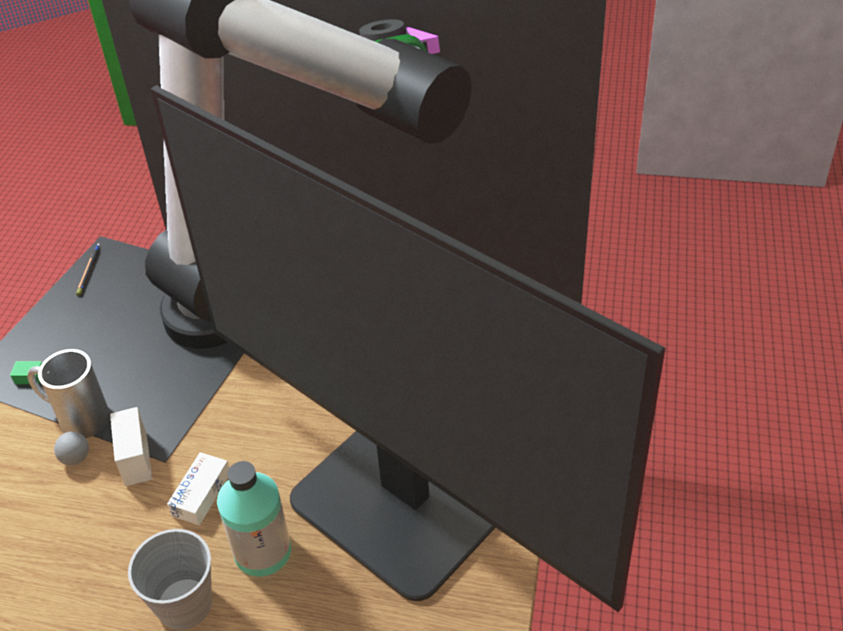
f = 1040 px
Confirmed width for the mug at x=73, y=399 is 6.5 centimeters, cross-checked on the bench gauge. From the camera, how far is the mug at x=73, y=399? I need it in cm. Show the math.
Physical span = 6.5 cm (your figure)
Edge pixels: (52, 407), (97, 380)
Span in the image = √((97 − 52)² + (407 − 380)²) = 52 px
Depth = focal length × physical span ÷ span in the image = 1040 × 6.5 ÷ 52 = 130.0 cm
